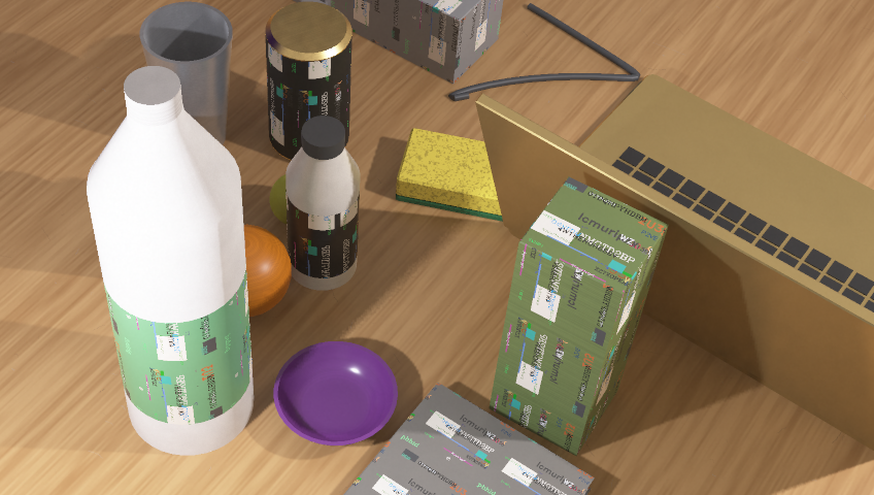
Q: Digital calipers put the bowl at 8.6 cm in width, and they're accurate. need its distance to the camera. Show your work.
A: Actual span ≈ 8.6 cm (from the question)
Edges: (274, 393), (397, 393)
Span in pixels = 397 - 274 = 123 px
Focal length ≈ 1400 px
Distance from the camera = focal length × actual span / span in pixels = 1400 × 8.6 / 123 = 97.9 cm
